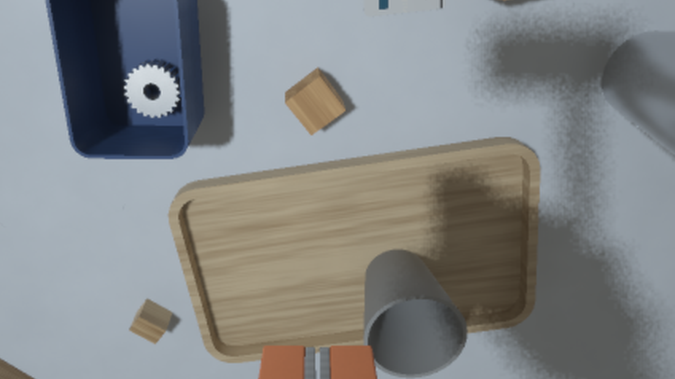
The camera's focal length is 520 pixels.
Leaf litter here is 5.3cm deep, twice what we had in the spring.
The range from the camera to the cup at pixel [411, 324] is 42cm.
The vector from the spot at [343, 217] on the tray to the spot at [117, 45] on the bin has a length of 20cm.
